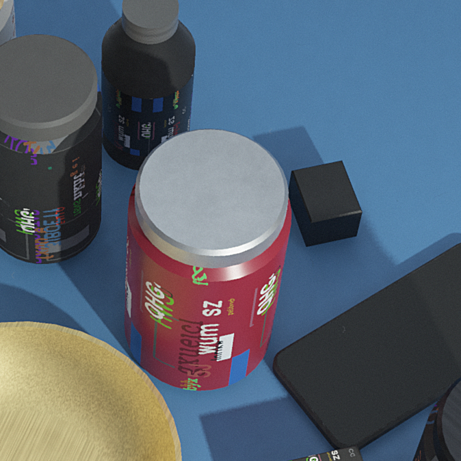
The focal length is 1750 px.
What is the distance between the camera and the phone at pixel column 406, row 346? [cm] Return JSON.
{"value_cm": 93.6}
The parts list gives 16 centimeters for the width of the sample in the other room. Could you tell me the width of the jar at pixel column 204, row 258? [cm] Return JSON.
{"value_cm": 7.7}
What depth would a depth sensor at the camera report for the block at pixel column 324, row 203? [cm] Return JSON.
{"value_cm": 96.2}
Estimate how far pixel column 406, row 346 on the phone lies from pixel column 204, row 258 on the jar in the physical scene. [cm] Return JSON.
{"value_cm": 17.2}
